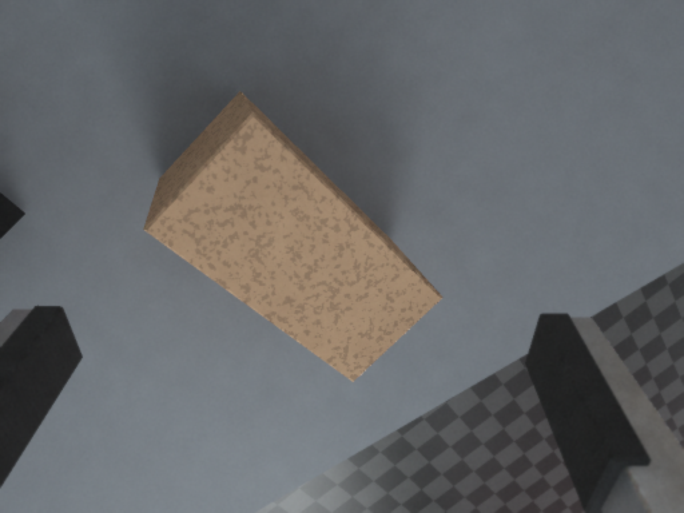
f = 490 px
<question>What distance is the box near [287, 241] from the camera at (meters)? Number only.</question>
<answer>0.147</answer>
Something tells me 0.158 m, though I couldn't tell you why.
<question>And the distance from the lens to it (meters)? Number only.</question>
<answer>0.147</answer>
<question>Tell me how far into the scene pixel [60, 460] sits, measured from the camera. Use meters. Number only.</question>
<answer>0.224</answer>
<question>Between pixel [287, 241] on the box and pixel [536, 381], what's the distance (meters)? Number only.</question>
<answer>0.078</answer>
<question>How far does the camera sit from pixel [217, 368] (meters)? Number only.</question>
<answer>0.224</answer>
